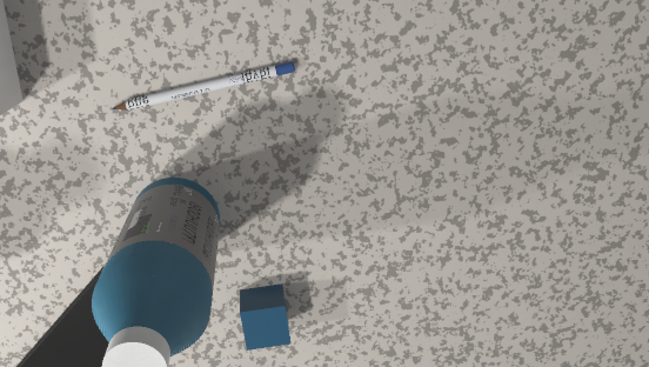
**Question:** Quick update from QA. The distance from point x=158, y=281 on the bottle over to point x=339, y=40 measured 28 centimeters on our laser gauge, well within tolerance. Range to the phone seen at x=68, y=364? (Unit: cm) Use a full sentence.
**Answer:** The distance between the lens and the phone seen at x=68, y=364 is 63.4 centimeters.

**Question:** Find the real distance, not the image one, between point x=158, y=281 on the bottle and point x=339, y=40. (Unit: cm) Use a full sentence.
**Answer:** A straight line from point x=158, y=281 on the bottle to point x=339, y=40 would be 28 centimeters long.

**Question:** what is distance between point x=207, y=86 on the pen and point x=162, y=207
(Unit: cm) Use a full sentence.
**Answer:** Between point x=207, y=86 on the pen and point x=162, y=207, the distance is 12 centimeters.

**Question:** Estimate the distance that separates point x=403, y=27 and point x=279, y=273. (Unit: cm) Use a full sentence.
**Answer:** Taking depth into account, point x=403, y=27 and point x=279, y=273 are 27.2 centimeters apart.

